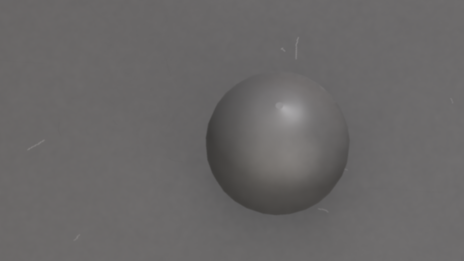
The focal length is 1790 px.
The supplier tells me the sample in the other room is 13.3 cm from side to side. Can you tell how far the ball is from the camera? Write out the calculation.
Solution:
True span ≈ 6.6 cm
Edge pixels: (205, 143), (349, 143)
Span in the image = 349 - 205 = 144 px
Distance from the camera = focal length · true span / span in the image = 1790 · 6.6 / 144 = 82.0 cm
